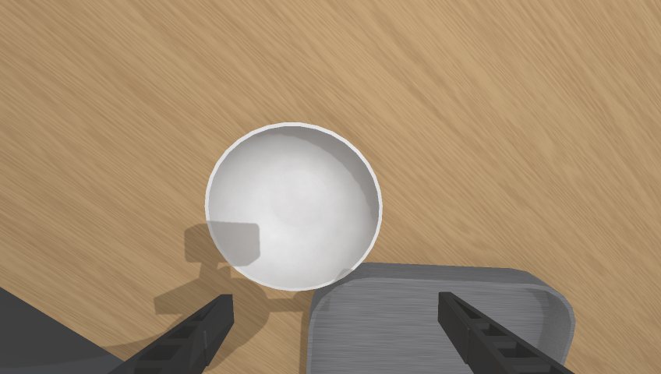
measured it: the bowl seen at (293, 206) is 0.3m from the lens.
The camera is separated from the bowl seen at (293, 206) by 0.3m.
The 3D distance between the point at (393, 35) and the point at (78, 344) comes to 0.885m.
